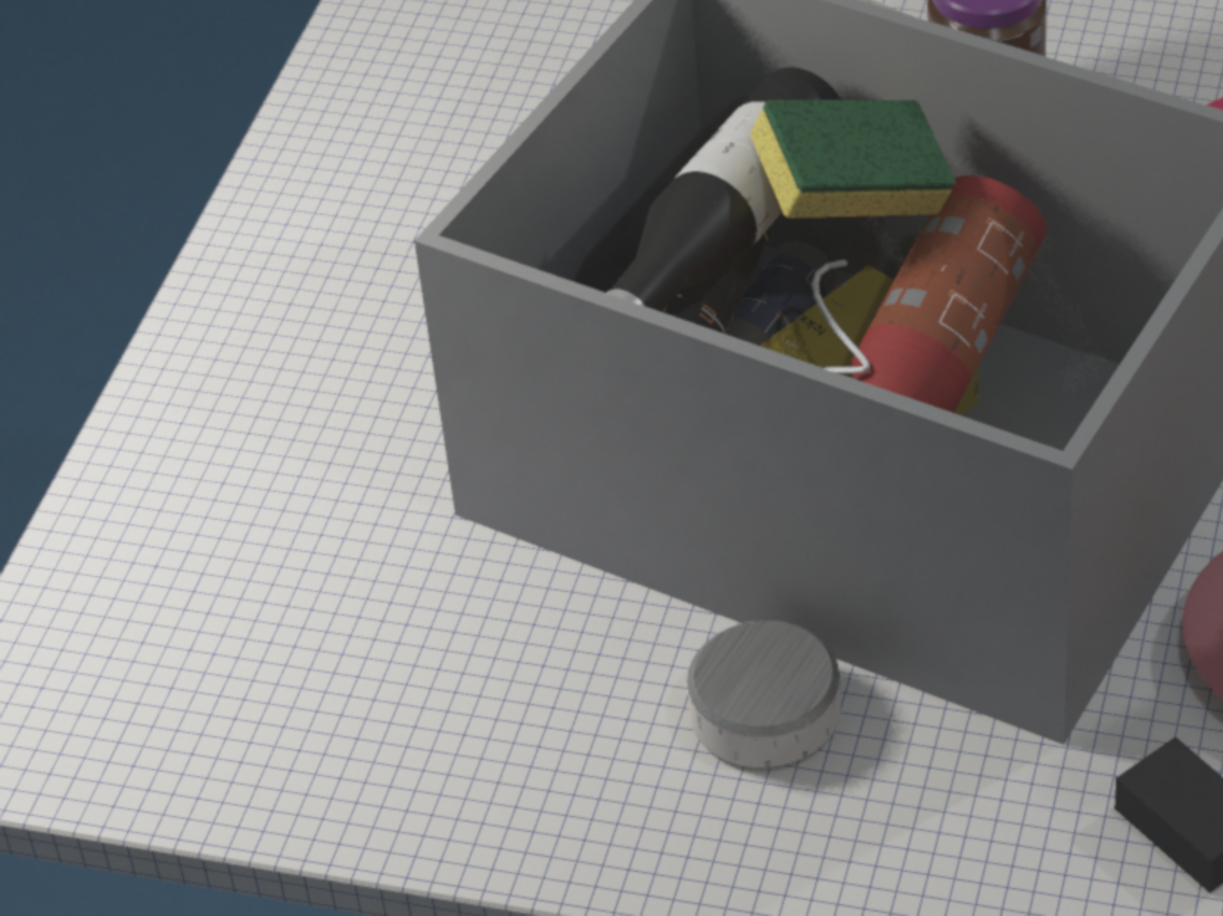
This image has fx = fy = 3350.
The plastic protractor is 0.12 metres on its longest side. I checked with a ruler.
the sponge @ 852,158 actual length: 0.1 metres
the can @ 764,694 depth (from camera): 1.9 metres
